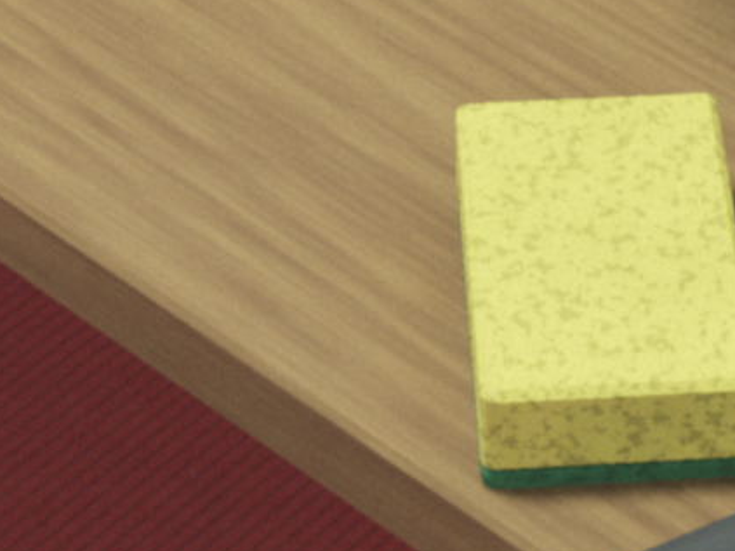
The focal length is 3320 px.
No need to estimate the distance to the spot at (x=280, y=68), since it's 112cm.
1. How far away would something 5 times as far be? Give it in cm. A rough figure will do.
It works out to 560cm.
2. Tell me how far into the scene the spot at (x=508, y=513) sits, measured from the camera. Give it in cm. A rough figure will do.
Depth: 98cm.
